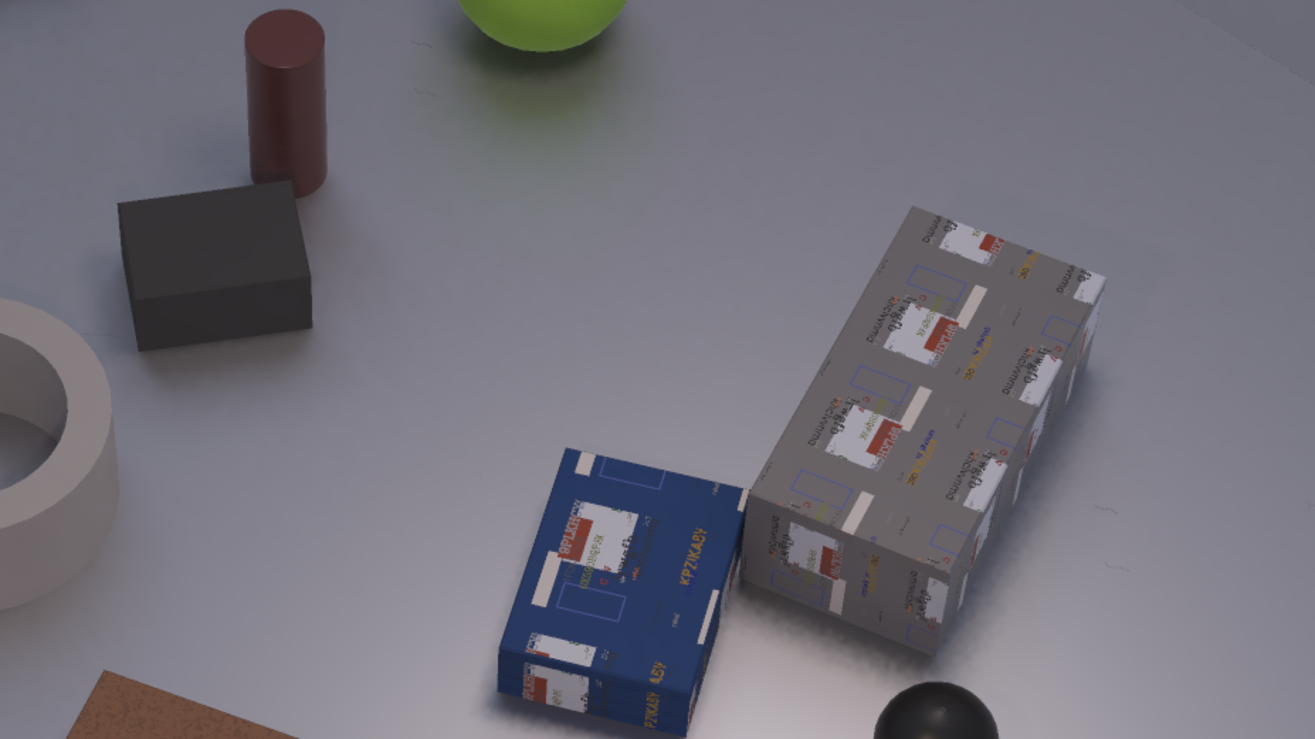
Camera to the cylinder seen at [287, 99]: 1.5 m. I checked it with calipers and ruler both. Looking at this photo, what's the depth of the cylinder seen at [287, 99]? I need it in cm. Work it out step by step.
Distance from the camera ~ 150.0 cm (from the question)
Answer: 150.0 cm
